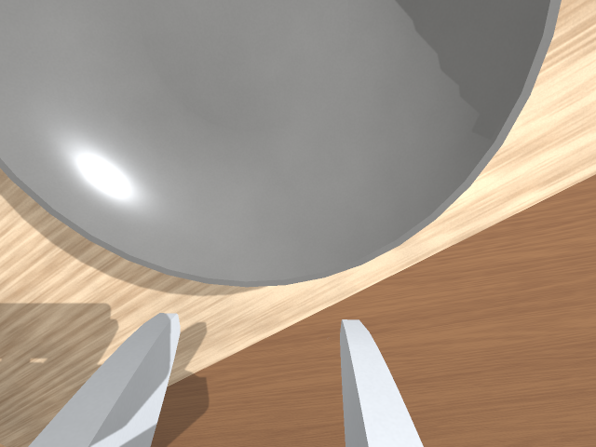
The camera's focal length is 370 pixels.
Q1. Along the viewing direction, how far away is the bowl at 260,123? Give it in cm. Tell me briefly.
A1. Estimated at 16 cm.

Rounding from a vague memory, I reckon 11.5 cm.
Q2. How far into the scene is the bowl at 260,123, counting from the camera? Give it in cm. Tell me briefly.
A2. It's roughly 16 cm from the lens.

